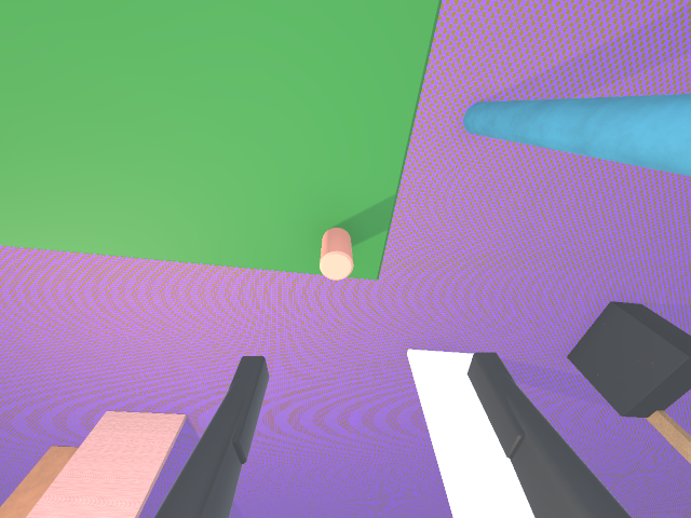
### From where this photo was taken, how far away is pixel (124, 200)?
Around 6.6in.

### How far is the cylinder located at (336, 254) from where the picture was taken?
Around 5.9in.

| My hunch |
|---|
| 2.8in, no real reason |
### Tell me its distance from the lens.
Around 5.9in.

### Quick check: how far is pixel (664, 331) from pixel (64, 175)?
Around 69in.

